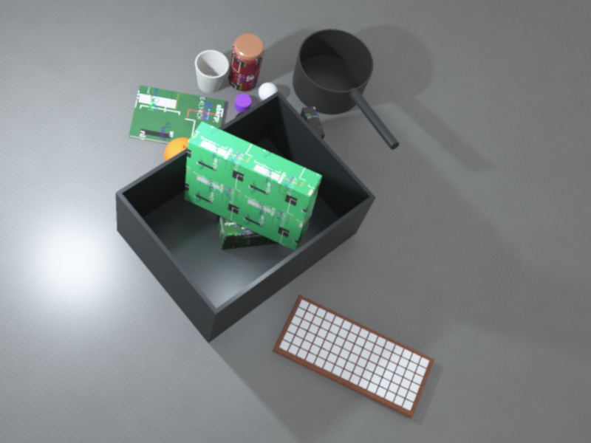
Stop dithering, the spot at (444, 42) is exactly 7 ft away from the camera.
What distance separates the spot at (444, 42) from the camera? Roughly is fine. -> Depth: 7 ft.
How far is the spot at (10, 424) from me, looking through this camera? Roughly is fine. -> 5 ft from the camera.
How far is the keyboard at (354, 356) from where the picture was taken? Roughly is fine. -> That's 6 ft.
